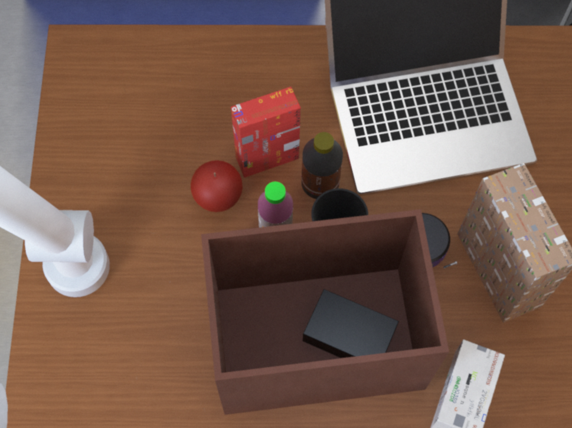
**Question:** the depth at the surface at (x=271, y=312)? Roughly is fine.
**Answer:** 1.5 m.

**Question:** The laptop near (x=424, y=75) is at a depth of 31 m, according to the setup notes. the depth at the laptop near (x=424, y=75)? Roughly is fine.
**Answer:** That 31 m doesn't fit this picture. I'd estimate 1.6 m.

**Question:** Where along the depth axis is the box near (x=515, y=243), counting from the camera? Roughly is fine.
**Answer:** 1.3 m.

